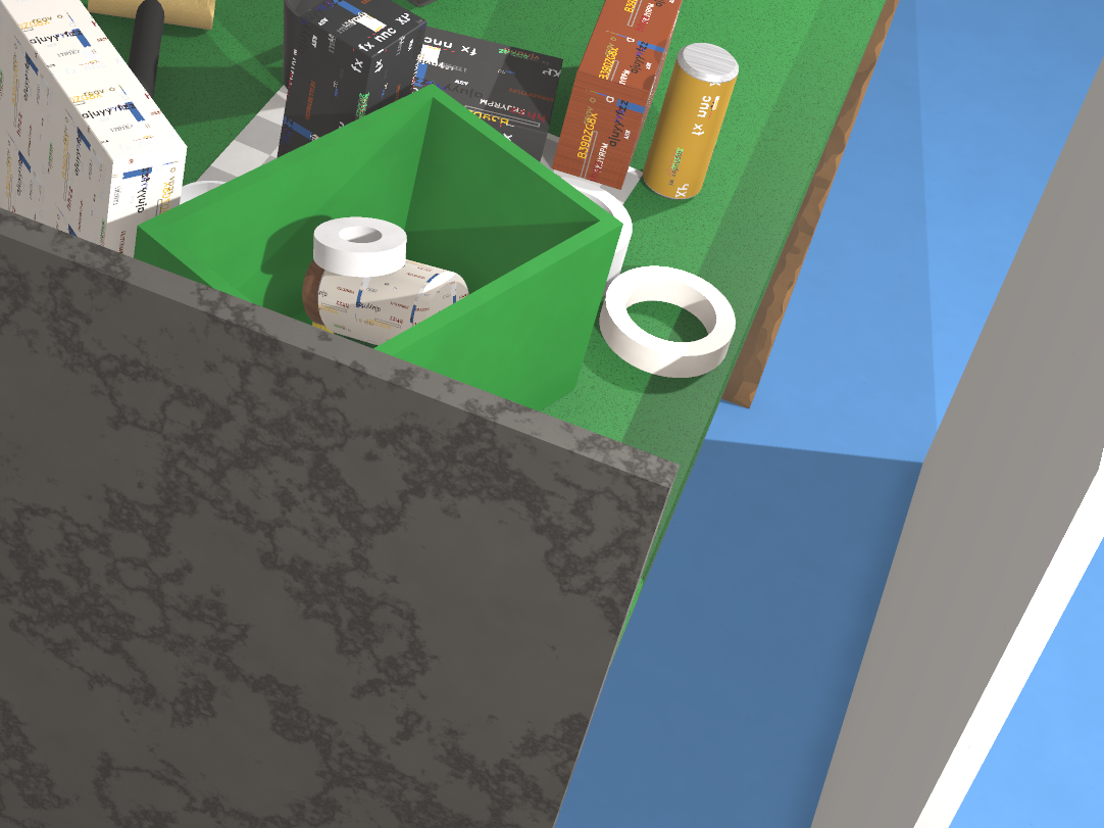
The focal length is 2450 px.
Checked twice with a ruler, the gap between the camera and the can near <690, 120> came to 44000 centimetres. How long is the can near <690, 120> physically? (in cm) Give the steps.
44000 centimetres can't be right, so I'll go by the picture.
Depth ≈ 208.1 cm
Edges: (665, 197), (713, 45)
Size in pixels = √((713 - 665)² + (197 - 45)²) = 159 px
True size = depth · size in pixels / focal length = 208.1 · 159 / 2450 = 13.5 cm
